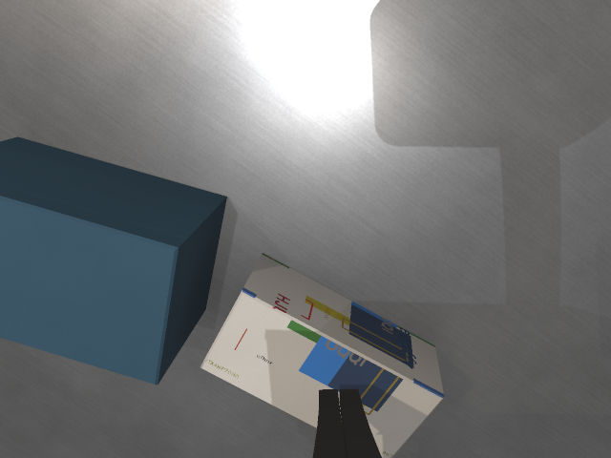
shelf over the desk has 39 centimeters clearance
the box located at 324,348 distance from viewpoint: 16.8 centimeters
